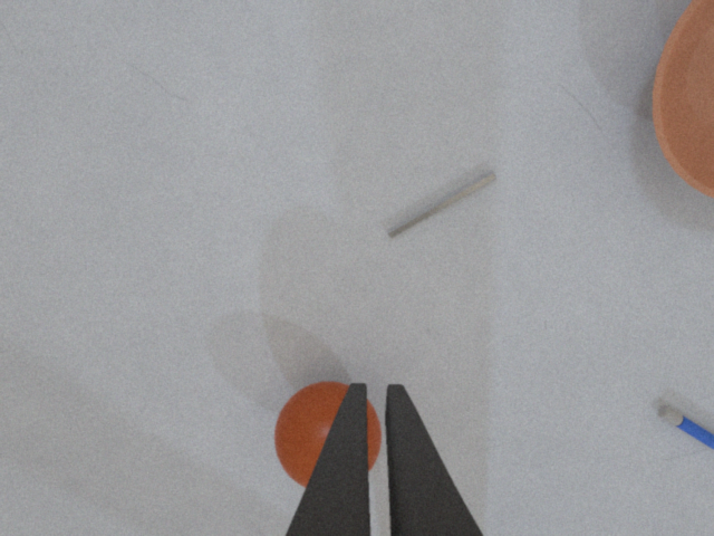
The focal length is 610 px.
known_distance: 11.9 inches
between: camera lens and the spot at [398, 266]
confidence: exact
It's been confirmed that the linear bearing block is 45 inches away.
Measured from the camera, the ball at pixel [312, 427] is 11.4 inches away.
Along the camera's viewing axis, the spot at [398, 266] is 11.9 inches out.
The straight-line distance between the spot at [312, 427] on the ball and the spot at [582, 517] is 7.6 inches.
